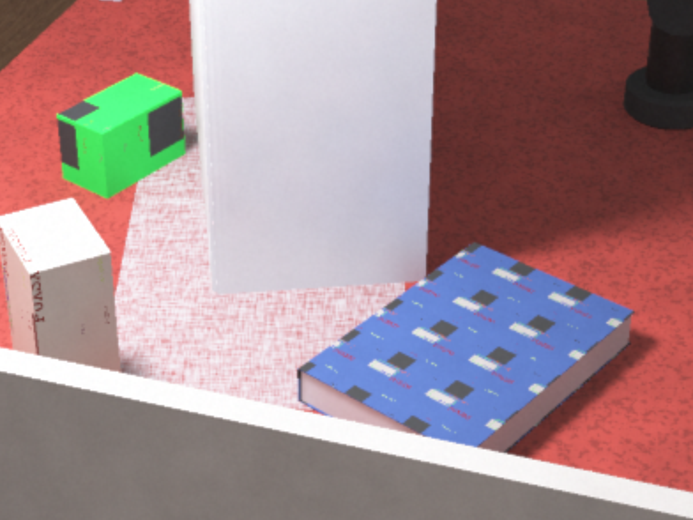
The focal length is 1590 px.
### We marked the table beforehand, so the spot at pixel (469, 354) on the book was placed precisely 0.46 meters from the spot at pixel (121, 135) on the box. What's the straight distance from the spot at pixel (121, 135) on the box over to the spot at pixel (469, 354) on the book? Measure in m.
0.46 meters

